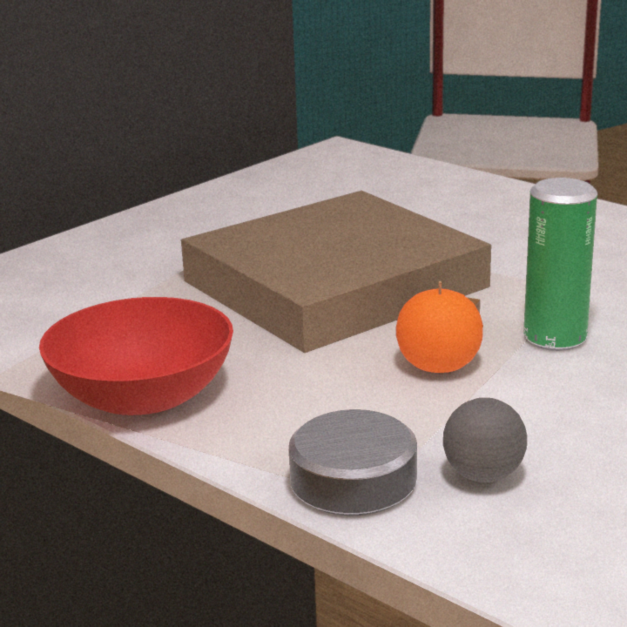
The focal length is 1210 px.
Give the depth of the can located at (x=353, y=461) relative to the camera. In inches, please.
30.5 inches
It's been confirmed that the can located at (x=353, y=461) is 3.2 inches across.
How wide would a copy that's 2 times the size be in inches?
6.4 inches
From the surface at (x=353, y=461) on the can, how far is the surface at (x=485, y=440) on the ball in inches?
3.4 inches
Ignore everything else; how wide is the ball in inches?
2.1 inches
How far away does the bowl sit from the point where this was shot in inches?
37.4 inches
